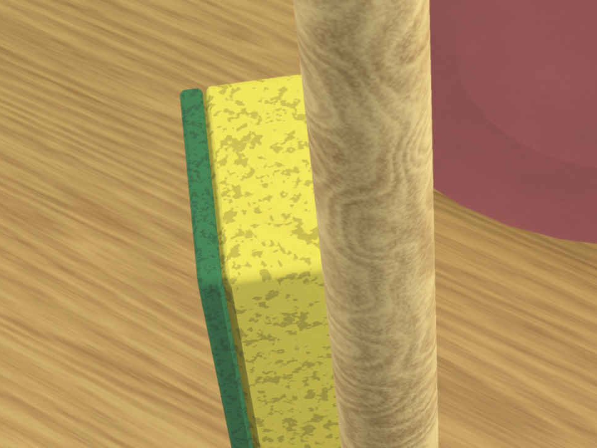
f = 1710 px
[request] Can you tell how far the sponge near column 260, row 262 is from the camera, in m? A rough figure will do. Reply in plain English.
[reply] The camera depth at the sponge near column 260, row 262 is 0.42 m.
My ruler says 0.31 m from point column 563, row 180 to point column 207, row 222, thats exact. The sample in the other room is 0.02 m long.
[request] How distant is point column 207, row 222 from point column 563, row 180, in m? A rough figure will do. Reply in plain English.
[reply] The straight-line distance between point column 563, row 180 and point column 207, row 222 is 0.31 m.
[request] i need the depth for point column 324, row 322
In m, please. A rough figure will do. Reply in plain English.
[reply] The distance between the lens and point column 324, row 322 is 0.41 m.
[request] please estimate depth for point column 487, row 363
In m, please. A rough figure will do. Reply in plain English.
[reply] The distance between the lens and point column 487, row 363 is 0.65 m.
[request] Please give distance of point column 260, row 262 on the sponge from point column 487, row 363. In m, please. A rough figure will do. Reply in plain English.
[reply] A string stretched from point column 260, row 262 on the sponge to point column 487, row 363 would measure 0.27 m.
